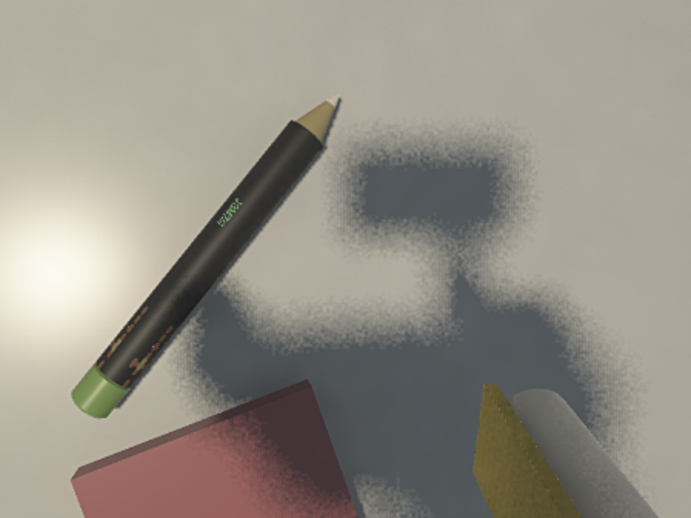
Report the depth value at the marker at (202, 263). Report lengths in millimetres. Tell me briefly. Roughly 173 millimeters from the viewpoint.
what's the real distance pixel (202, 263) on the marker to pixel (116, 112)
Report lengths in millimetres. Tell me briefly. The distance is about 61 millimeters.
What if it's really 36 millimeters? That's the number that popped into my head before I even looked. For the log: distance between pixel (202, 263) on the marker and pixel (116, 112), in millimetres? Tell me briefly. ~61 millimeters
